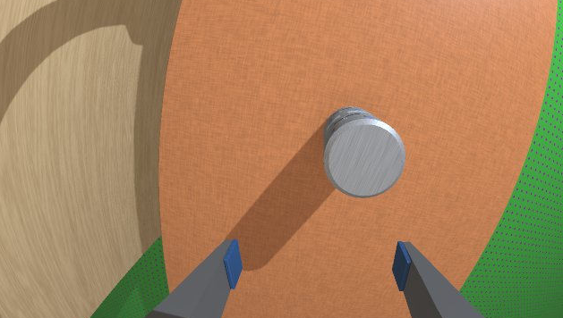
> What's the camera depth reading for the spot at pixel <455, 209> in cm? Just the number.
31
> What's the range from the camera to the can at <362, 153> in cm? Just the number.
19
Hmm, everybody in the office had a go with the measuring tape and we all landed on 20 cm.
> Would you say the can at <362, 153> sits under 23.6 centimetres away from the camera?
Yes.
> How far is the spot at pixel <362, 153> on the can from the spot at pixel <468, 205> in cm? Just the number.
26.5
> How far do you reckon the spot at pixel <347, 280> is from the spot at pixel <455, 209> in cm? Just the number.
21.2
